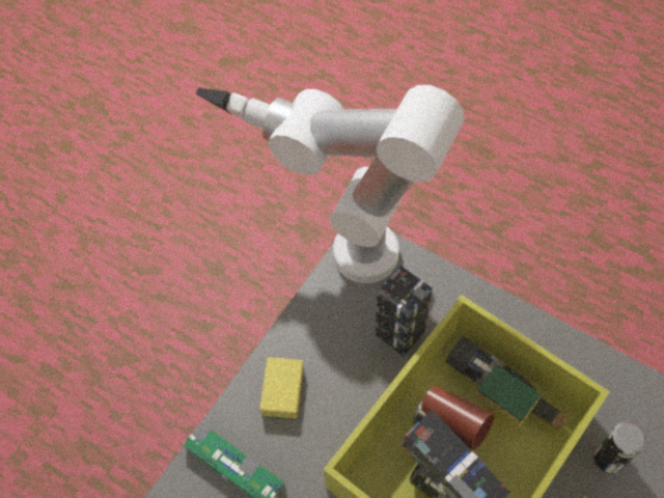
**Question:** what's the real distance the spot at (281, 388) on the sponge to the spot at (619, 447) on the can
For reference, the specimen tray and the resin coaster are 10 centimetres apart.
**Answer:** 58 centimetres

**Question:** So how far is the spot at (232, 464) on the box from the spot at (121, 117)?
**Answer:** 154 centimetres

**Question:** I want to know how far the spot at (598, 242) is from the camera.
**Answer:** 236 centimetres

